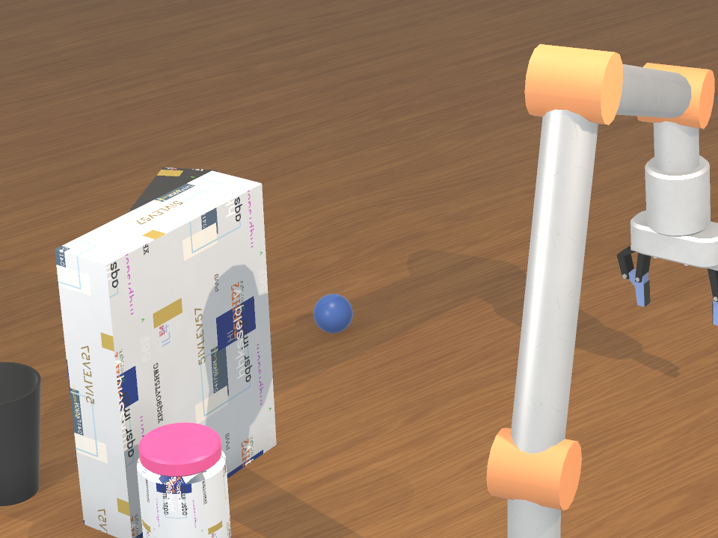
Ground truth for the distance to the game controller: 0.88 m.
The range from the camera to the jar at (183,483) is 1.61 m.
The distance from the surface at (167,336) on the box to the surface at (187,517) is 0.16 m.
